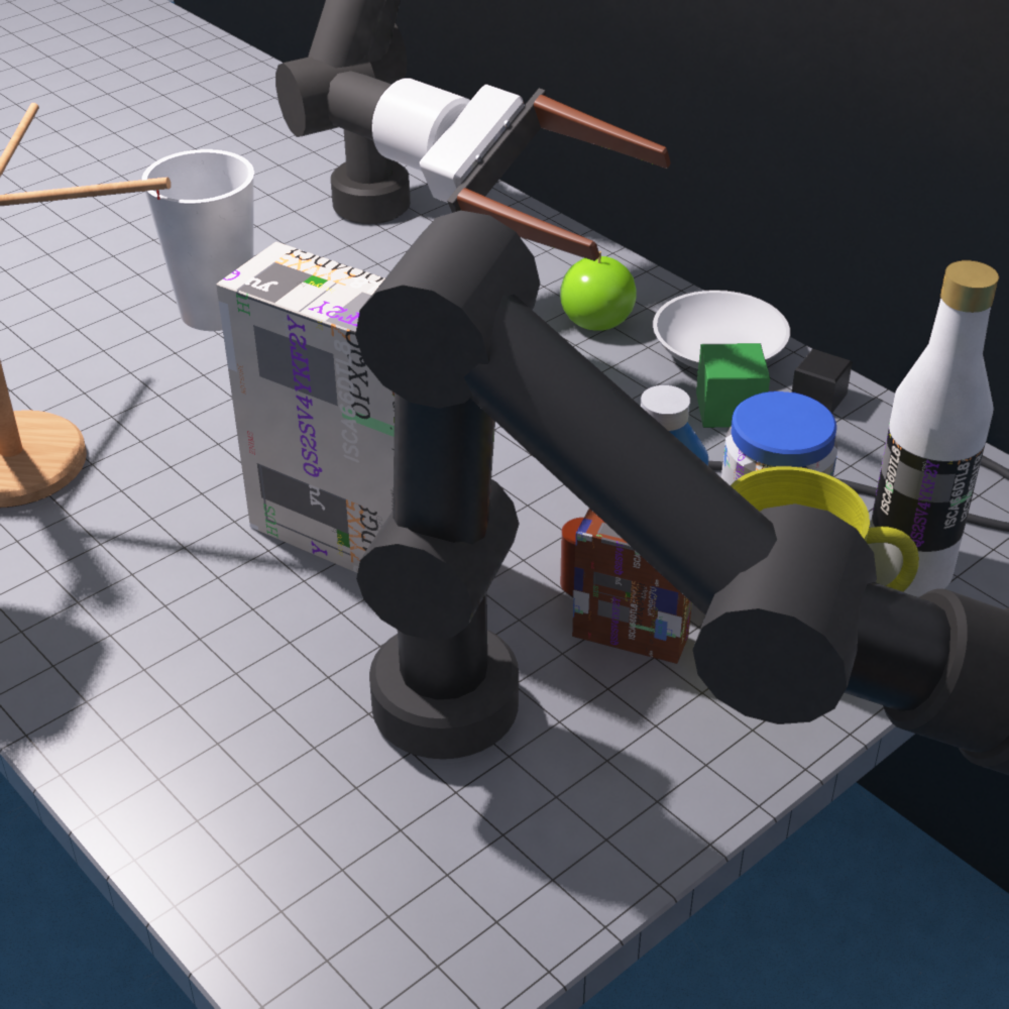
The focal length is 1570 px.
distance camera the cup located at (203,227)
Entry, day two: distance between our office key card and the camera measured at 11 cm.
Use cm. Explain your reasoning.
True size ≈ 6.0 cm
Edge pixels: (158, 240), (252, 240)
Size in pixels = 252 − 158 = 94 px
Depth = focal length × true size / size in pixels = 1570 × 6.0 / 94 = 100.2 cm
